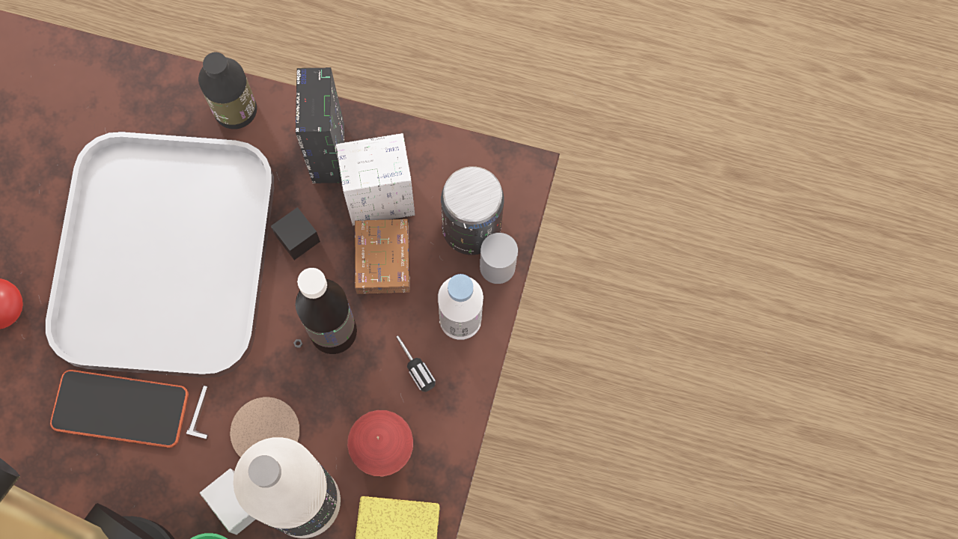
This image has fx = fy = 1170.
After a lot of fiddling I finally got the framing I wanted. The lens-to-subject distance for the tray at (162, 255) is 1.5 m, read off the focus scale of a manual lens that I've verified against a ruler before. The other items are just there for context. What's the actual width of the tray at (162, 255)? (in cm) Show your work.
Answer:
Depth ≈ 150.0 cm (your figure)
Edges: (59, 241), (263, 268)
Apparent size = sqrt((263 - 59)^2 + (268 - 241)^2) = 206 px
Physical size = depth * apparent size / focal length = 150.0 * 206 / 1170 = 26.4 cm
